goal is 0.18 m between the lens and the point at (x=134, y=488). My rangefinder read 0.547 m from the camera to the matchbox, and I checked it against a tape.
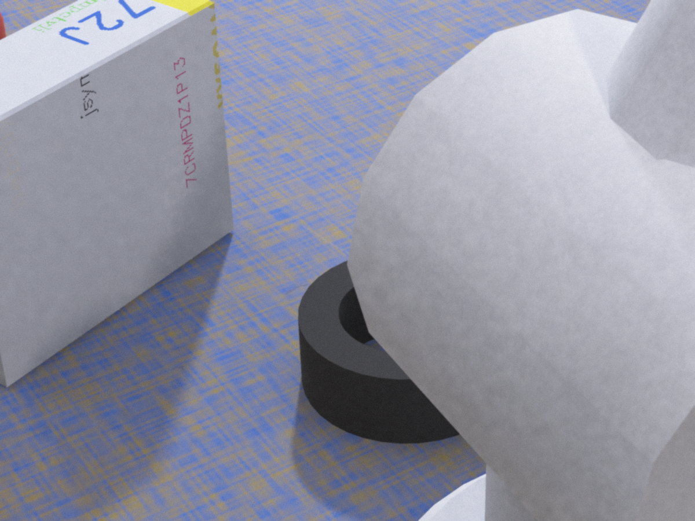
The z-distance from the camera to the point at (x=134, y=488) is 0.358 m.
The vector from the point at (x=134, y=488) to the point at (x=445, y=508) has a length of 0.088 m.
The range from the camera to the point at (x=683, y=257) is 0.204 m.
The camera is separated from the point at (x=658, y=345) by 0.2 m.
